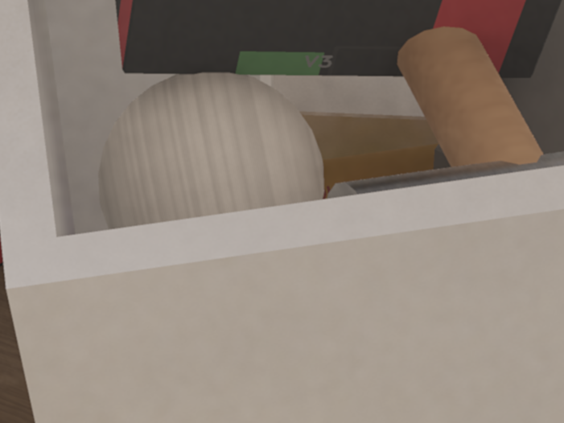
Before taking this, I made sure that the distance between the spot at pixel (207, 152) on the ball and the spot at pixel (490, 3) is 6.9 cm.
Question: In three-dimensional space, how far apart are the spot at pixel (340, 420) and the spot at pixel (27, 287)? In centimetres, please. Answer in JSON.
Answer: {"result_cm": 8.1}

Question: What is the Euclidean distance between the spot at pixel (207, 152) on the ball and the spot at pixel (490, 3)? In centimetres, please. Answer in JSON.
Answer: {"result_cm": 6.9}

